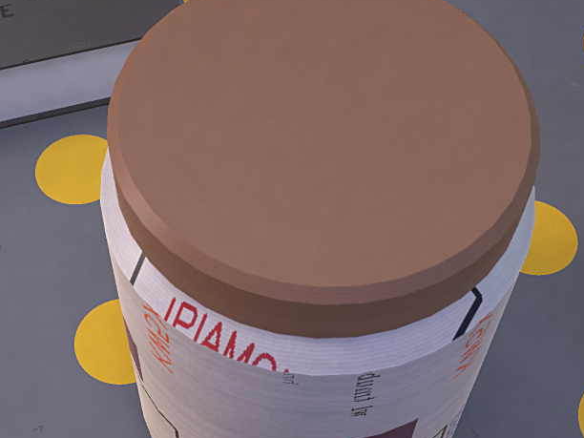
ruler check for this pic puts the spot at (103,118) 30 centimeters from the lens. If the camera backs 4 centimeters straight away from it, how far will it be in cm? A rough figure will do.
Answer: It works out to 34 centimeters.
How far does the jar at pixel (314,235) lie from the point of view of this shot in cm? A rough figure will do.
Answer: That's 16 centimeters.
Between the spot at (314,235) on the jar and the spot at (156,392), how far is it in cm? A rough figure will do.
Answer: I get 6 centimeters.
